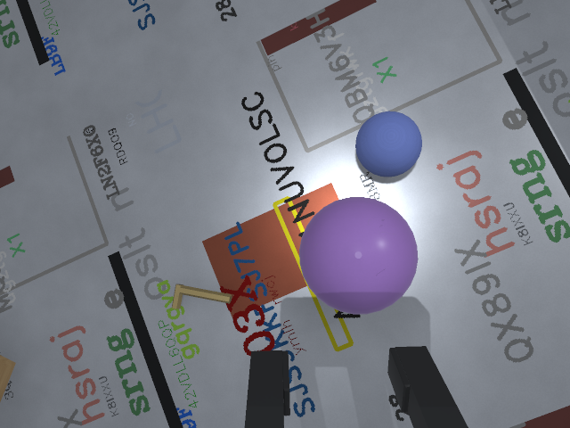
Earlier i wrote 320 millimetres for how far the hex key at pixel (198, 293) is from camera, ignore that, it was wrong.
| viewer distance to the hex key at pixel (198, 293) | 284 millimetres |
